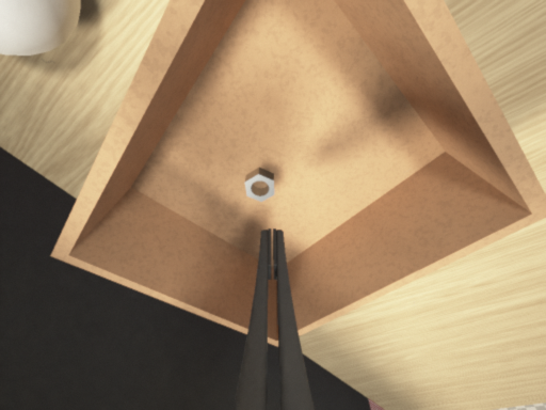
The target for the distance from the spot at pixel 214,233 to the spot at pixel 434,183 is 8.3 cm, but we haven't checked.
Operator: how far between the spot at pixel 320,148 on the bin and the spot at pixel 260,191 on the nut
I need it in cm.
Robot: ~5 cm
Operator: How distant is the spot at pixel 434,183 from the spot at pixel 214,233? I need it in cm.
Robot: ~16.2 cm
